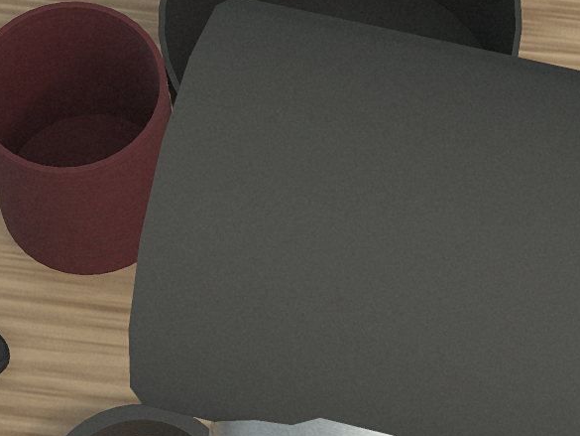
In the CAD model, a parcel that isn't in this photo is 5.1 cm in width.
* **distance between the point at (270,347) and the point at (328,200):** 3.5 cm
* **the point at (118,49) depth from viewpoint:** 125.7 cm
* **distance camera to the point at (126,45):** 124.9 cm
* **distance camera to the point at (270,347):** 57 cm
